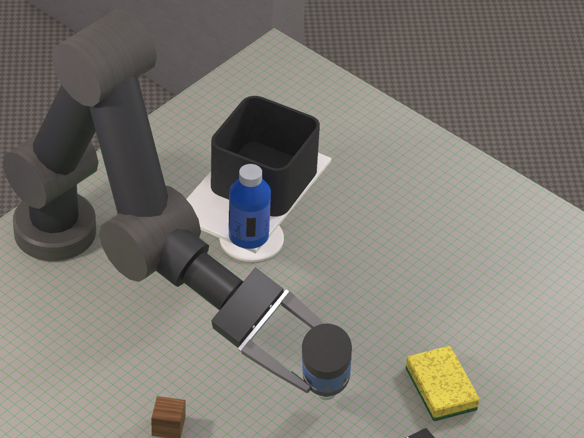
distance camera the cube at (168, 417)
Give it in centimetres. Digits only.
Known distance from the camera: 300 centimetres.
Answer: 300
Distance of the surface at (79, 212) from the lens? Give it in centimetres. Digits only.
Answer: 331
